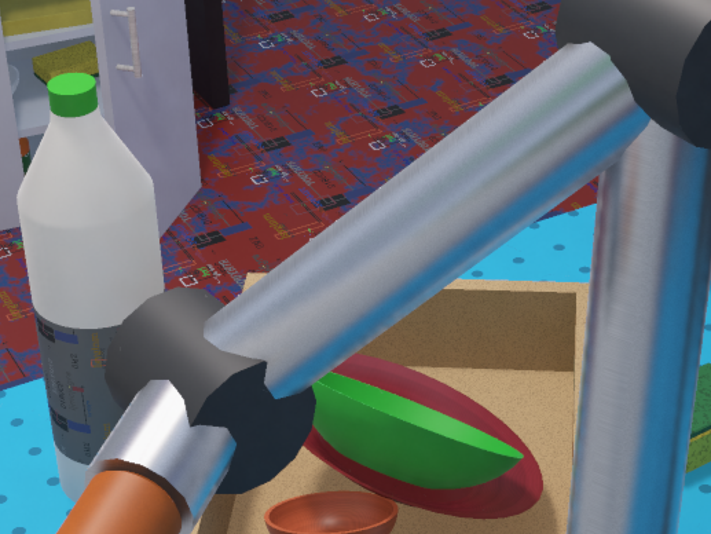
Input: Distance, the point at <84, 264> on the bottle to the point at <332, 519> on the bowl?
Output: roughly 0.23 m
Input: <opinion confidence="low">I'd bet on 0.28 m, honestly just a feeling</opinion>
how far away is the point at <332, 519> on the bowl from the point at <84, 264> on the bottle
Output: roughly 0.23 m
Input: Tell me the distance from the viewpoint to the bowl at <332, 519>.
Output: roughly 1.266 m
